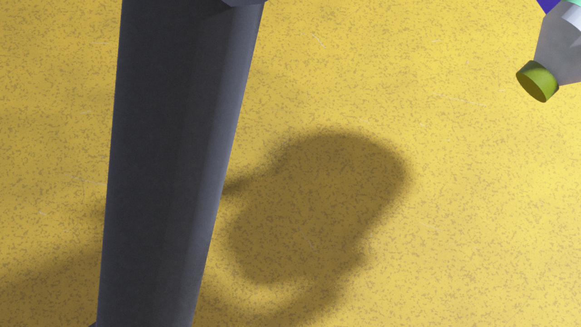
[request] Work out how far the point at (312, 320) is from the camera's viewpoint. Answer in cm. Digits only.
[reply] 78
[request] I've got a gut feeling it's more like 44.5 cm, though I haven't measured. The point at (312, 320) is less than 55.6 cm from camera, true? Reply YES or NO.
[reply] NO
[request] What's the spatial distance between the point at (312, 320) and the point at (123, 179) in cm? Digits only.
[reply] 41.8
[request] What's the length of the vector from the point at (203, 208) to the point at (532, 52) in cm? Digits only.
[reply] 66
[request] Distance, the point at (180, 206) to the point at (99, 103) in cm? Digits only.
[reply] 51.3
